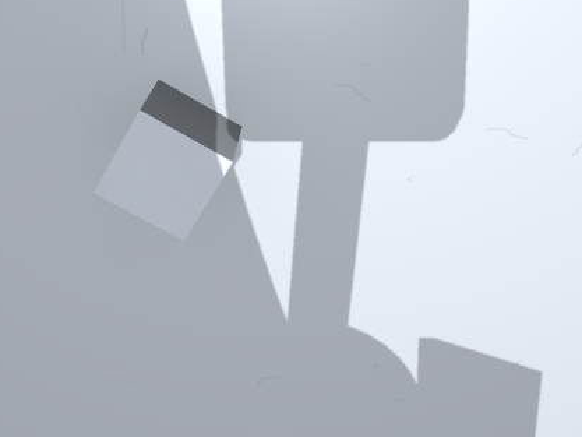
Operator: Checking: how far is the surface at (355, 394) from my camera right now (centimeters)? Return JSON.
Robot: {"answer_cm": 29.1}
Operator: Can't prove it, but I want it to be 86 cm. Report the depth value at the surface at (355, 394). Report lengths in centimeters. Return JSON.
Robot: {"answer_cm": 29.1}
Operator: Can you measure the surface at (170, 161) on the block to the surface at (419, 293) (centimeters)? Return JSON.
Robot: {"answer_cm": 9.3}
